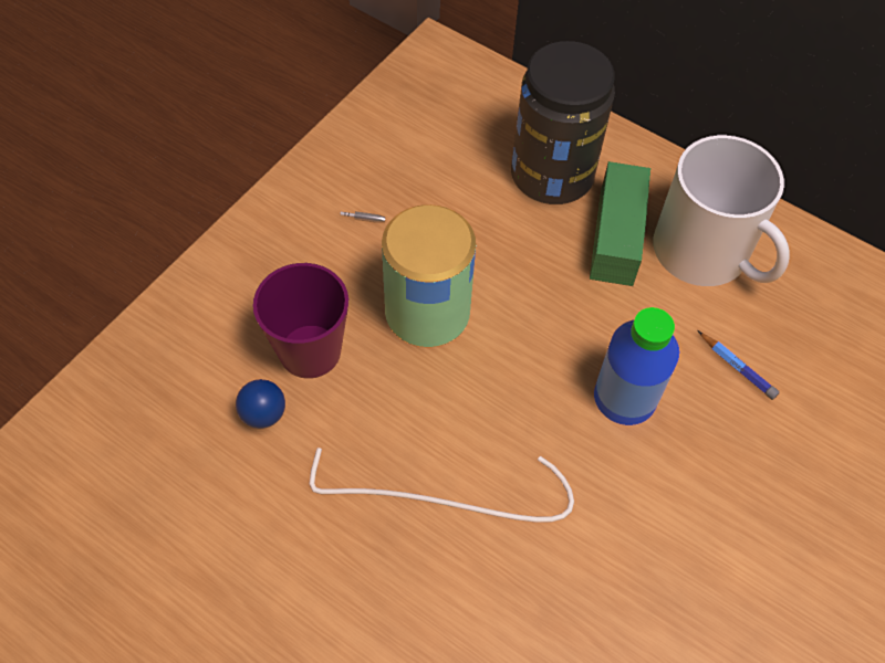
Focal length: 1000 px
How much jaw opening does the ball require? About 3.8 centimetres.
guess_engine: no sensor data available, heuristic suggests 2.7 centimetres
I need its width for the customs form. Close to 3.8 centimetres.
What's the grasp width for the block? The block: about 4.1 centimetres.
